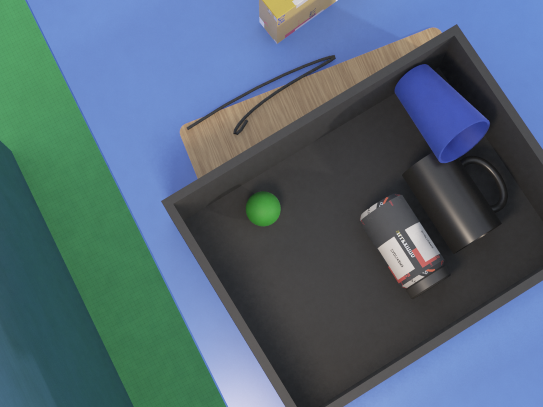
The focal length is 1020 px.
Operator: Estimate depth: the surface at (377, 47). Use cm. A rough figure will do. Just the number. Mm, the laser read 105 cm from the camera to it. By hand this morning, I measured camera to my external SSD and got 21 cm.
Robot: 105
